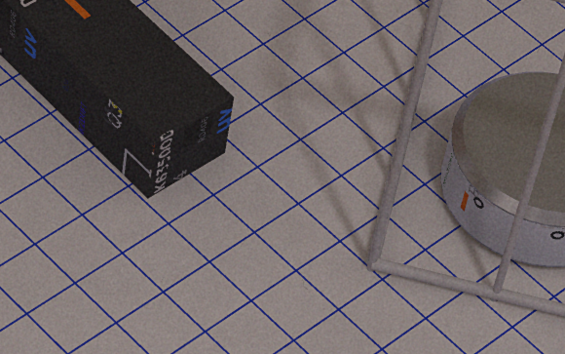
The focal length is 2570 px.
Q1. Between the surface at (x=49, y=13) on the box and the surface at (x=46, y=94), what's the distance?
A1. approximately 3.7 centimeters

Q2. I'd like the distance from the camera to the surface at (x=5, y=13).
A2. approximately 108.7 centimeters

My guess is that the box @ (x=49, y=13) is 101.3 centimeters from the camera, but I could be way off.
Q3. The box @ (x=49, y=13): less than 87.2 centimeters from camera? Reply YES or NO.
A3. NO

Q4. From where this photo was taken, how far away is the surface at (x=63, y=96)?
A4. approximately 108.1 centimeters

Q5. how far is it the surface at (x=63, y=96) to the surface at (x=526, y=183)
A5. approximately 20.8 centimeters

